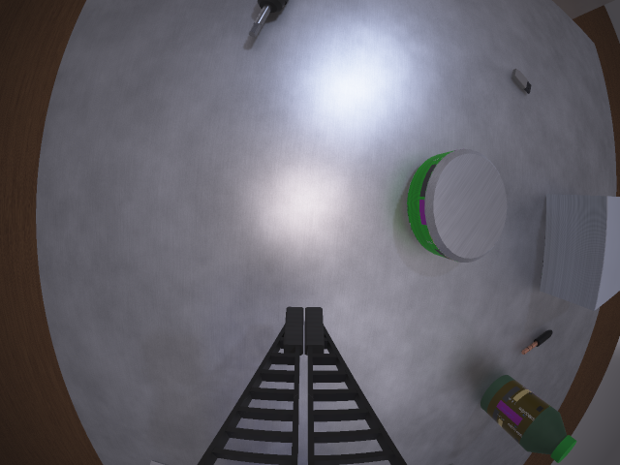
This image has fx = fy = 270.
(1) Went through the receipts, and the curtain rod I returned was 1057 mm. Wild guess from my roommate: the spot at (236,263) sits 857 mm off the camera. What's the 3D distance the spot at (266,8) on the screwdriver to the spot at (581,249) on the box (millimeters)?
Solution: Roughly 365 mm.
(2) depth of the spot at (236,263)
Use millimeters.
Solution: Roughly 187 mm.
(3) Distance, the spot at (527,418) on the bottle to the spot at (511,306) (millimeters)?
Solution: Roughly 132 mm.
